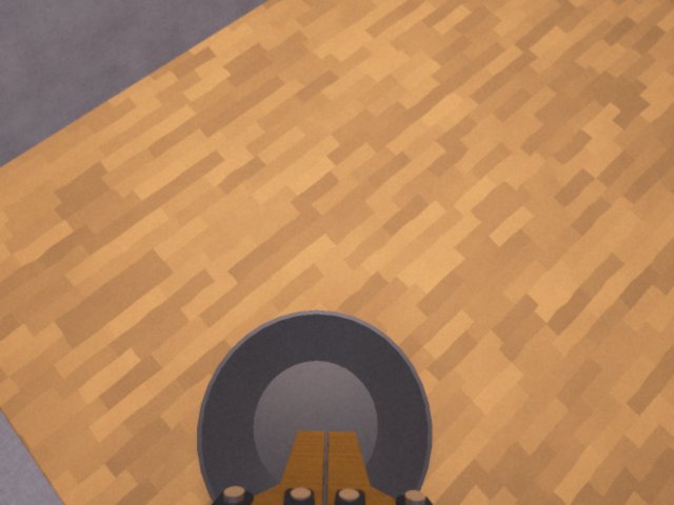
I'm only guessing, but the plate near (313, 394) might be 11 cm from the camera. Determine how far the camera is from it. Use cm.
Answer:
32.7
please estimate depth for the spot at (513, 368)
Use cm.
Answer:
34.4
